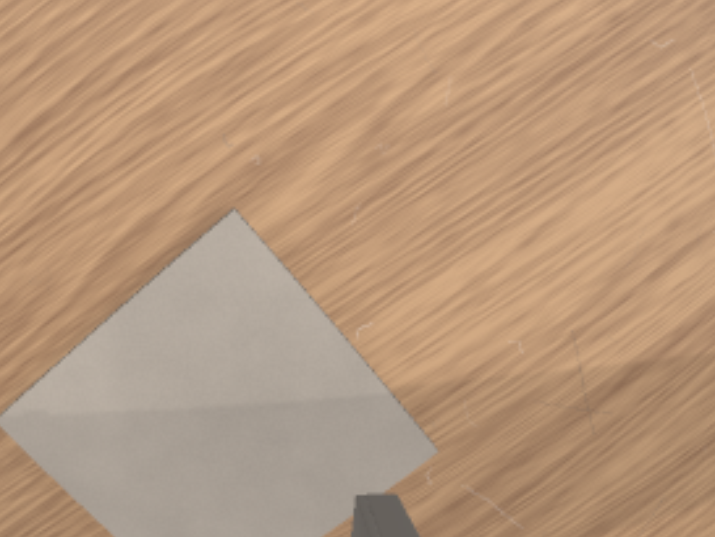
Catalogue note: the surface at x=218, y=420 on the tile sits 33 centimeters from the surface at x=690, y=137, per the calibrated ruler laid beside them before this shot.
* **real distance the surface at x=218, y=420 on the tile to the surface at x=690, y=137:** 33 centimeters
